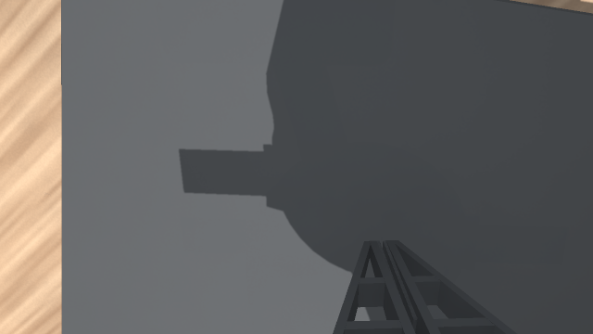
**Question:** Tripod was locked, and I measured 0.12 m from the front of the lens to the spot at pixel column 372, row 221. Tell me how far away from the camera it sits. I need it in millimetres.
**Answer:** 120 mm

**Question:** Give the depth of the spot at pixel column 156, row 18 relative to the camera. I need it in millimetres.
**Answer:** 112 mm

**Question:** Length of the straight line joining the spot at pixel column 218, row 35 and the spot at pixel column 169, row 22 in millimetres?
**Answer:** 16 mm

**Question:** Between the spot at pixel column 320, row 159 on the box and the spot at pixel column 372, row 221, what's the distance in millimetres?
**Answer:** 27 mm

